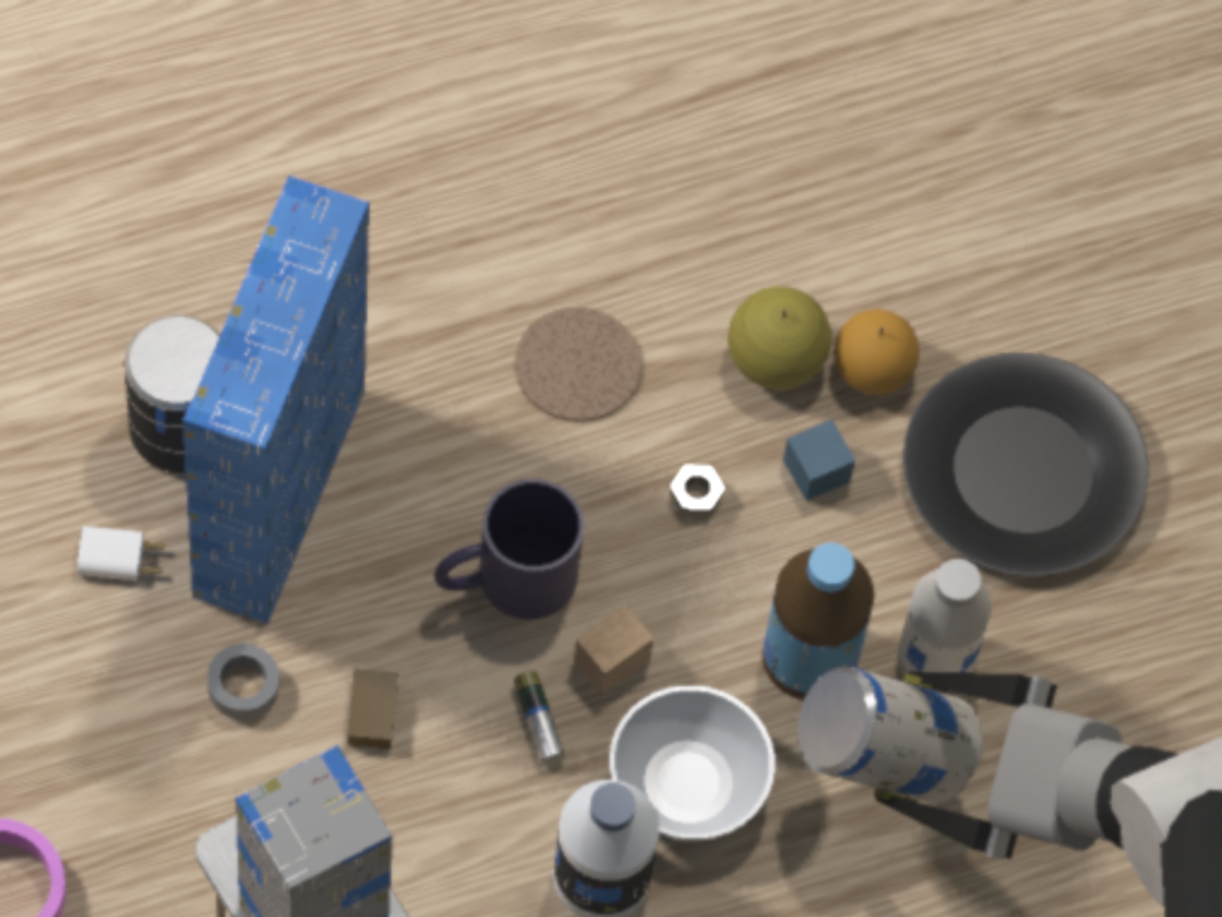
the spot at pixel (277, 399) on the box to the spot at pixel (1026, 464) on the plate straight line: 0.6 m
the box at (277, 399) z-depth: 3.3 m
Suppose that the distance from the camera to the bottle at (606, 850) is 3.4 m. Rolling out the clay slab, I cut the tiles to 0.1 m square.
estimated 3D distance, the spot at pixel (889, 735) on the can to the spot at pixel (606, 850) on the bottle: 0.2 m
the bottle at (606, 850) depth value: 3.4 m
